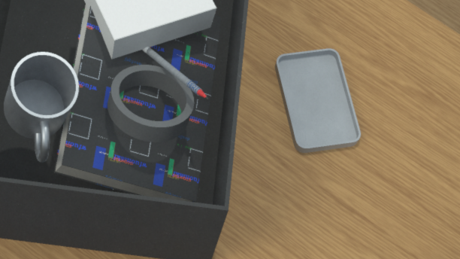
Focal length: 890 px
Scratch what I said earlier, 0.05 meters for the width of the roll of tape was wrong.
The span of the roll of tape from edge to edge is 0.09 meters.
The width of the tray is 0.09 meters.
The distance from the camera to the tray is 1.15 meters.
